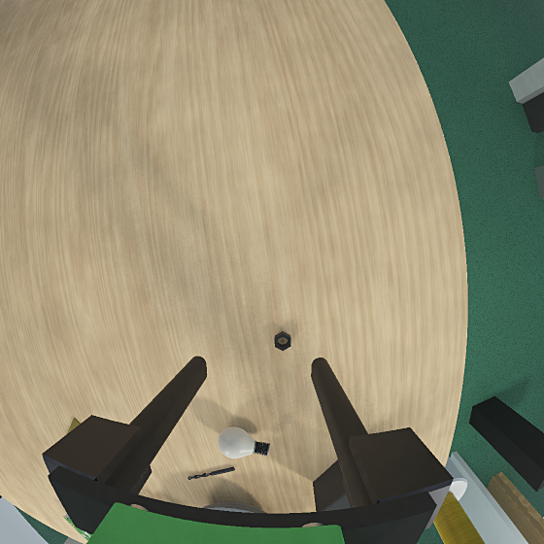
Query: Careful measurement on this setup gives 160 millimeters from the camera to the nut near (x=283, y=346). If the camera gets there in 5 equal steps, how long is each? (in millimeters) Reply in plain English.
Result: That comes to 32 millimeters.
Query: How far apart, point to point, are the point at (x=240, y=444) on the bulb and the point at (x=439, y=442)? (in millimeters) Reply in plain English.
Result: I get 172 millimeters.
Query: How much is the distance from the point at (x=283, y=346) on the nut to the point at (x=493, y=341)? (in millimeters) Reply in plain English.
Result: Straight line: 1148 millimeters.
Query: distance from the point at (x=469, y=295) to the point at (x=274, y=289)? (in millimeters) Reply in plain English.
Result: I get 976 millimeters.
